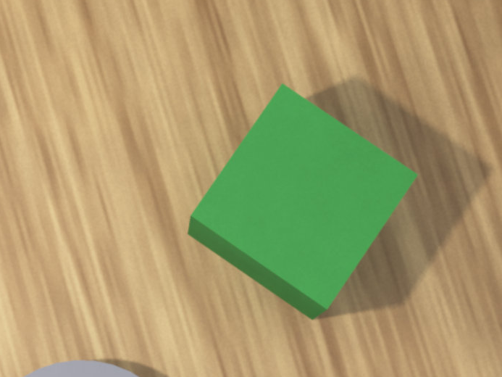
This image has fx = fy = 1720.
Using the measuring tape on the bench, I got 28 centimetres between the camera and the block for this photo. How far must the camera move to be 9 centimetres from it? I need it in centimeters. That comes to 19 centimetres.
